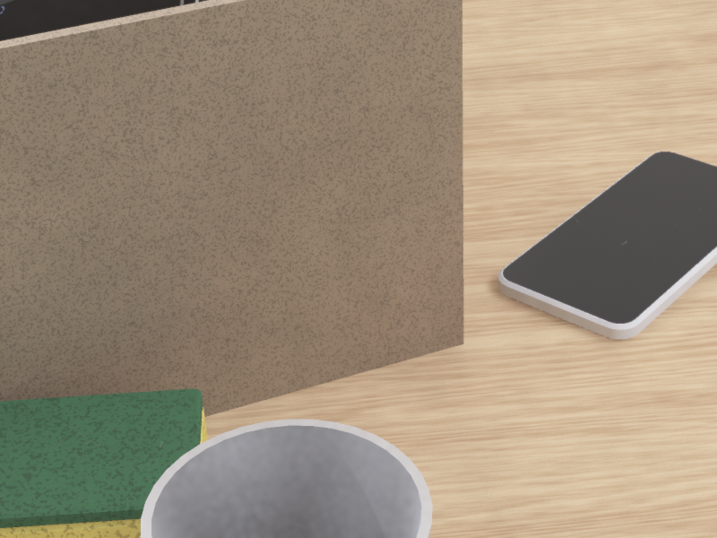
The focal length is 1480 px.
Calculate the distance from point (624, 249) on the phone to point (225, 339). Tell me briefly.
~7.6 inches
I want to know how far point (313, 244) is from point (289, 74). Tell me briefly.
My estimate is 2.8 inches.
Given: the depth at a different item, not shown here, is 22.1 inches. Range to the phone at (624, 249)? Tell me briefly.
About 25.8 inches from the camera.
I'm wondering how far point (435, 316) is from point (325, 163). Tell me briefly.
Around 3.7 inches, point to point.
